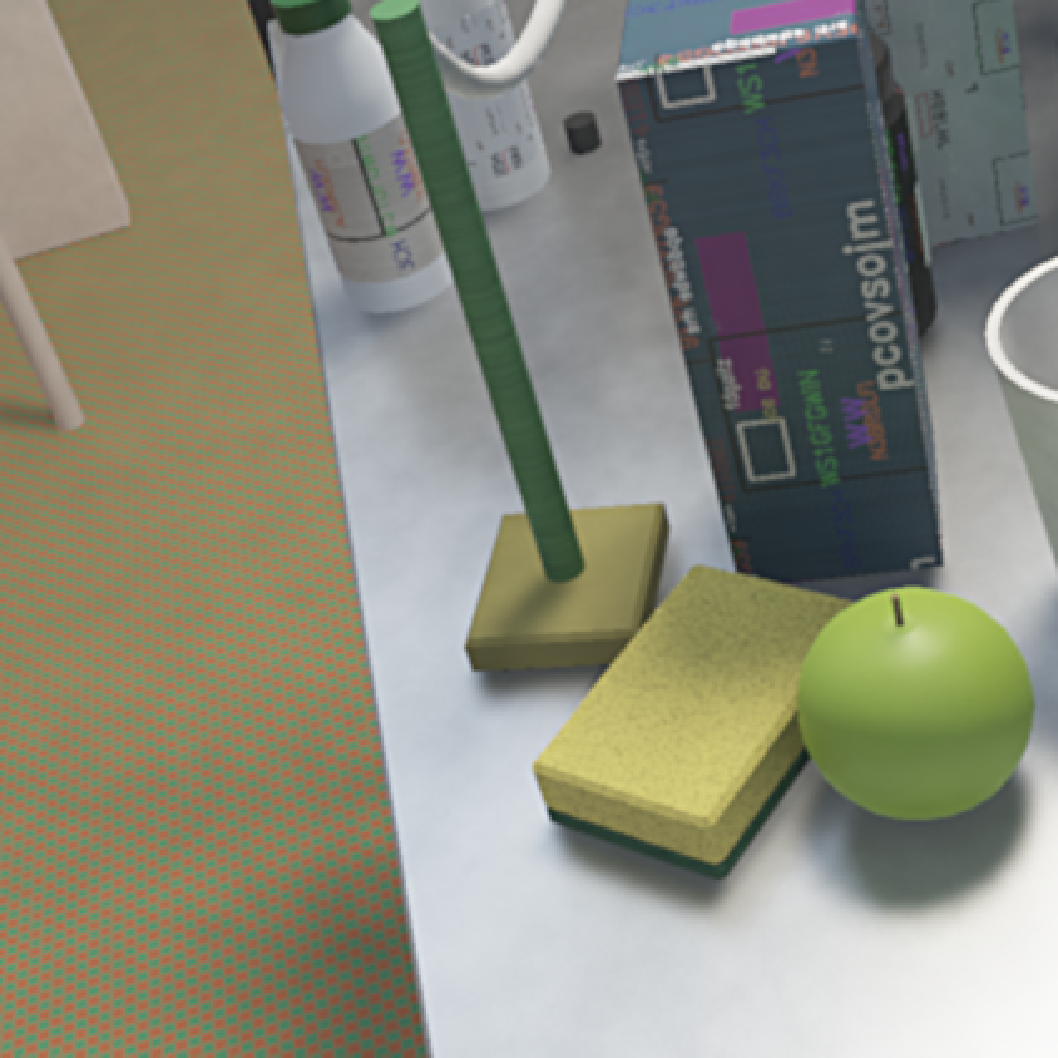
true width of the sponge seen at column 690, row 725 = 6.6 cm
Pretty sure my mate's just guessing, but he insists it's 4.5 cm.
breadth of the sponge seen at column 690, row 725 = 6.6 cm
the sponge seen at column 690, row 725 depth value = 61.7 cm
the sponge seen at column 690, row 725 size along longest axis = 9.9 cm
